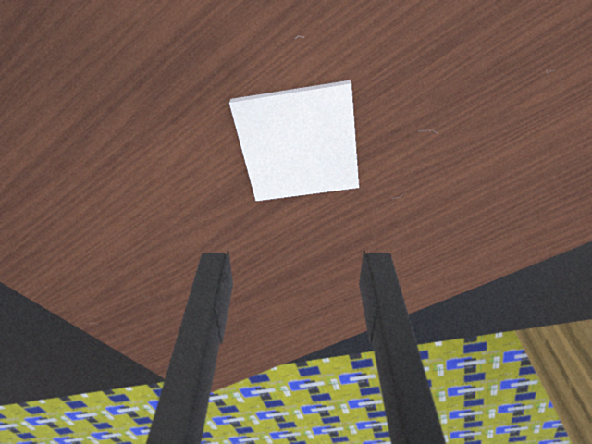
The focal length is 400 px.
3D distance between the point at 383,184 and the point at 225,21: 5.1 inches
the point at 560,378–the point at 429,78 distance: 48.8 inches
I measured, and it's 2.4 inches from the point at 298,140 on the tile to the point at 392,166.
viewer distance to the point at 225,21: 7.5 inches
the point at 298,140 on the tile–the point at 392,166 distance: 2.4 inches
